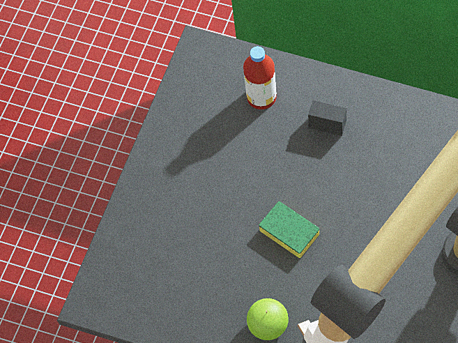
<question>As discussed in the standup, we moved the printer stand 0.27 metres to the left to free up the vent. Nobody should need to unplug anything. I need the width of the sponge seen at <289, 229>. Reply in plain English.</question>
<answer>The width of the sponge seen at <289, 229> is 0.08 metres.</answer>
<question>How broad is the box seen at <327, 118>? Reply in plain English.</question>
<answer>The true width of the box seen at <327, 118> is 0.08 metres.</answer>
